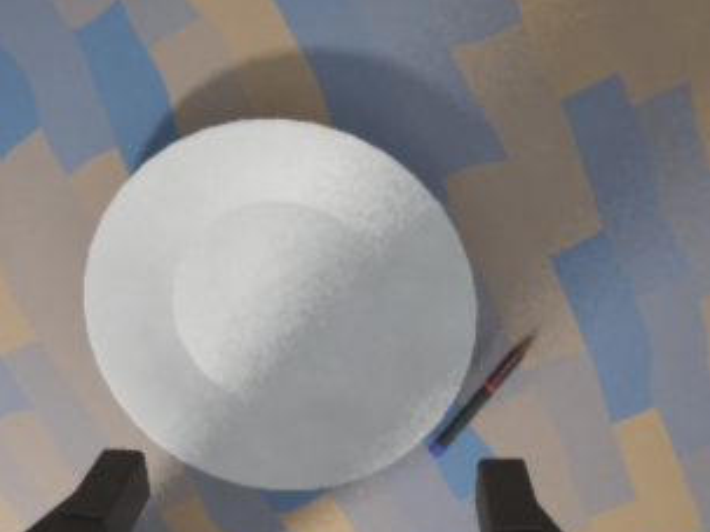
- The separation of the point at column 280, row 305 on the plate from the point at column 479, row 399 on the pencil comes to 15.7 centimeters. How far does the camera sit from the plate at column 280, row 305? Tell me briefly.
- 51.4 centimeters.
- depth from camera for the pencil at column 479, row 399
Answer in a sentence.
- It's 52.4 centimeters away.
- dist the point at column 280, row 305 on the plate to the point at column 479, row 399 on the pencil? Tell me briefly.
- Straight line: 15.7 centimeters.
